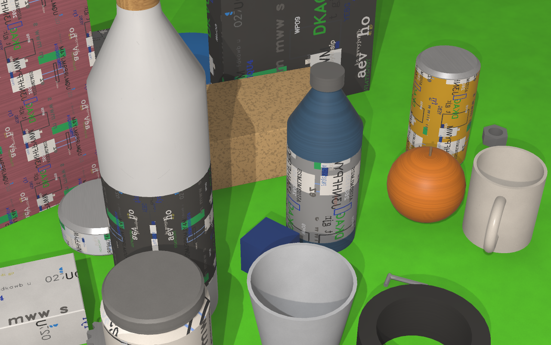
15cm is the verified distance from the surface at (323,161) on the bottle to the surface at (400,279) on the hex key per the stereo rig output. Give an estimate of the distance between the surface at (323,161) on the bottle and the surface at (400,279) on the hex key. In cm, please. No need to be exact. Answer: 15cm
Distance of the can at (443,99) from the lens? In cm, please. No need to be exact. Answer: 95cm
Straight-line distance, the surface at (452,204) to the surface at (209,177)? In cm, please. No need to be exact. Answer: 29cm
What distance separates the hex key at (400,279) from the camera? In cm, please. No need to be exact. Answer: 87cm
